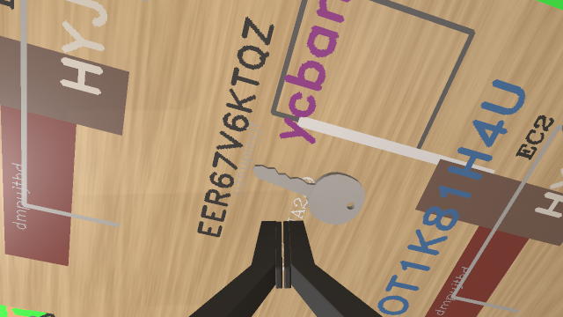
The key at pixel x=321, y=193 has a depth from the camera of 138mm.
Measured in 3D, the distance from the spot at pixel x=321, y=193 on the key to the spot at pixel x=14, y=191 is 138mm.
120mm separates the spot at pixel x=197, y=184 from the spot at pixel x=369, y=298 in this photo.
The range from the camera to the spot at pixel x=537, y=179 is 153mm.
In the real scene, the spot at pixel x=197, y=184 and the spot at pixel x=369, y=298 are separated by 120mm, point to point.
